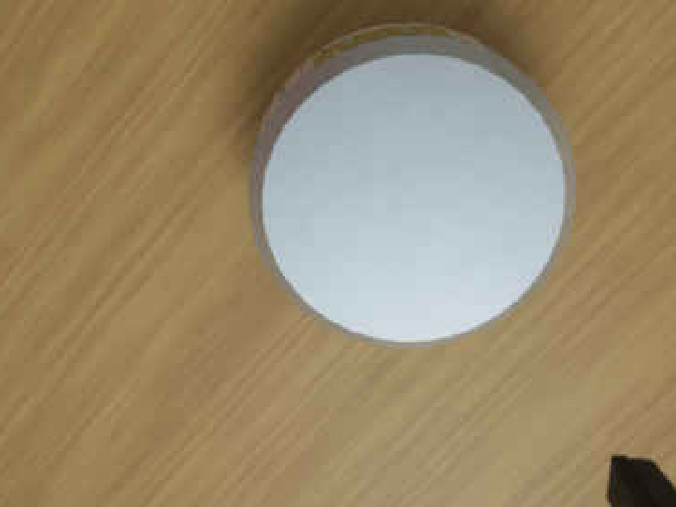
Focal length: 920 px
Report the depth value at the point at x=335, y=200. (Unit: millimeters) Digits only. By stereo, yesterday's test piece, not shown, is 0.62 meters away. 236
